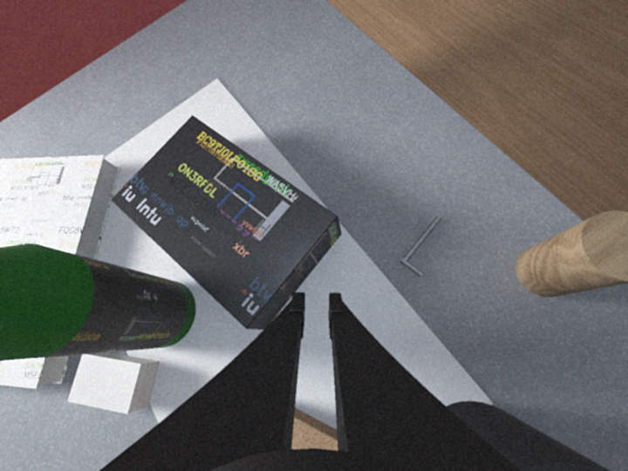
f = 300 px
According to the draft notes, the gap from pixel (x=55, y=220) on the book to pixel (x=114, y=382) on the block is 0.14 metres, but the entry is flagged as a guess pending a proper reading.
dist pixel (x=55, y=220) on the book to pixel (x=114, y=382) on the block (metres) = 0.174
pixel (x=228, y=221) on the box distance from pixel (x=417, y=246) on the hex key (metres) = 0.16
